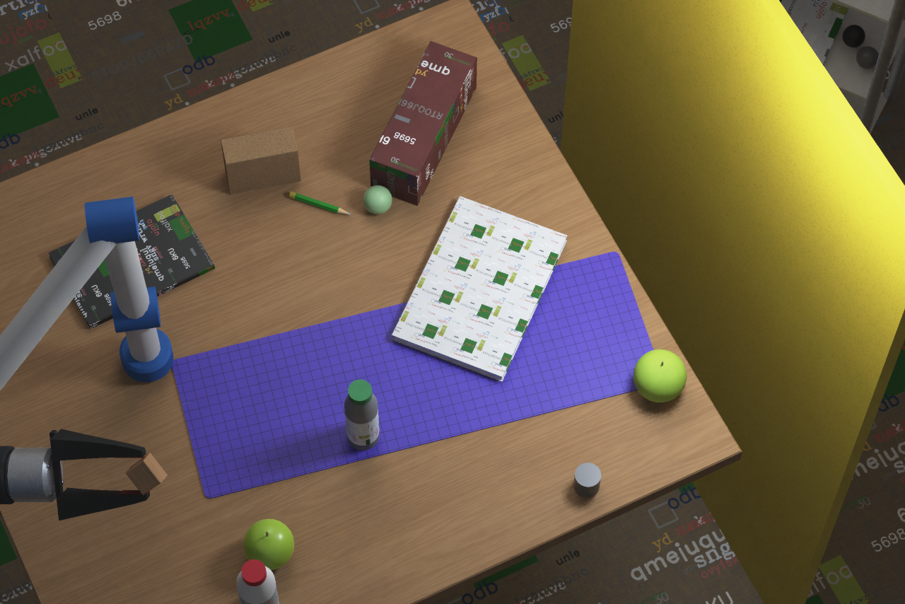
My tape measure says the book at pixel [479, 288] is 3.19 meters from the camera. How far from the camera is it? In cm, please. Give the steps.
Depth = 319.0 cm, as given
There's nothing to calculate: the depth is 319.0 cm.
